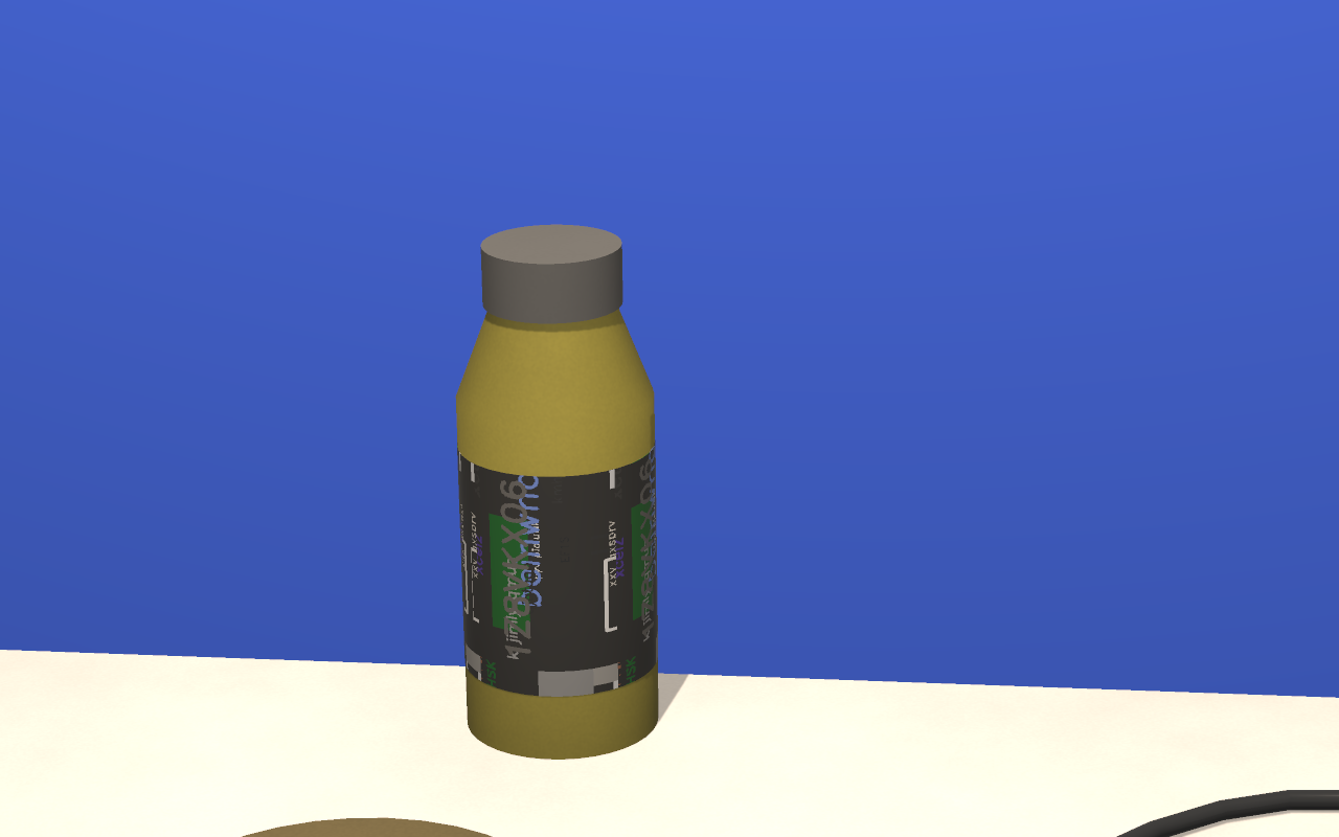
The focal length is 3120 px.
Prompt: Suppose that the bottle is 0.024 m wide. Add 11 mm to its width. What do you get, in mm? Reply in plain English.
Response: That would be 35 mm.

